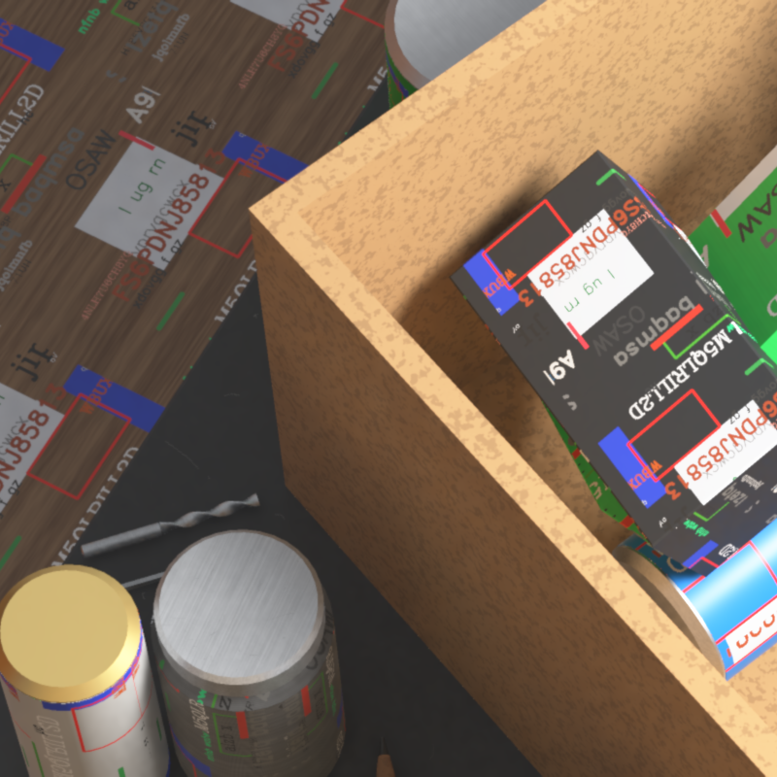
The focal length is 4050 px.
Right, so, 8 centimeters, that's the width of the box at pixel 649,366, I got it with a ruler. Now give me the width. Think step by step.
Physical size = 8.0 cm (your figure)
There's nothing to calculate: the width is 8.0 cm.
